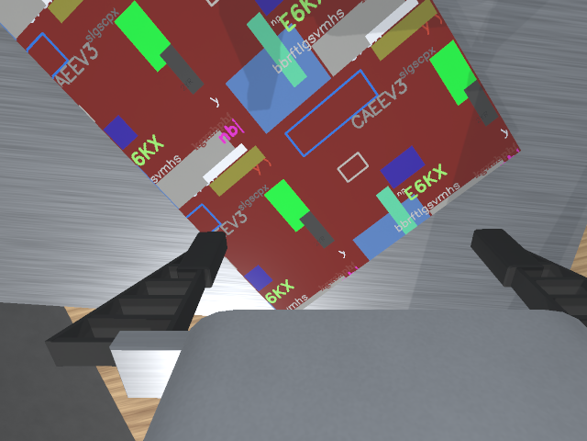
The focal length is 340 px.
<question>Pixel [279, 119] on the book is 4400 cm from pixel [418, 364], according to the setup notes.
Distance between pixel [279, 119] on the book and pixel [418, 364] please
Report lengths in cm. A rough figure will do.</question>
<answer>I think there's been a mix-up: it looks like 15 cm, not 4400 cm.</answer>
